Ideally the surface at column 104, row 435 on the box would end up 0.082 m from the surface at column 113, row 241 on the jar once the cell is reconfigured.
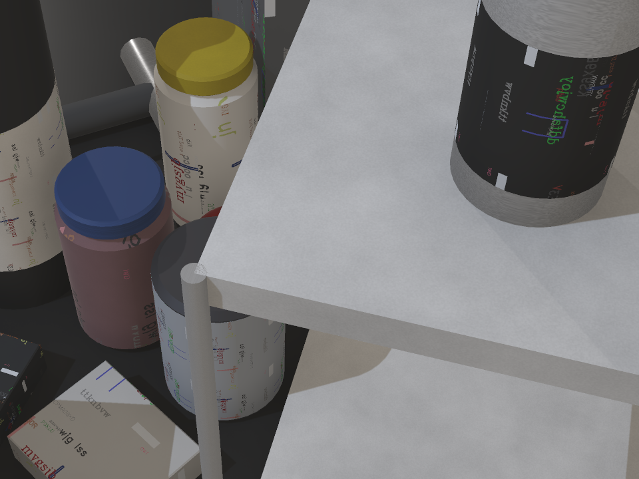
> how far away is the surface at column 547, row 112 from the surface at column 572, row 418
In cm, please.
35 centimeters.
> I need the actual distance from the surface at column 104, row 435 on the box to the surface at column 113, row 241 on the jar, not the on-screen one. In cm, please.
11.1 centimeters.
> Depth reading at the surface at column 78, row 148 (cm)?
79.8 centimeters.
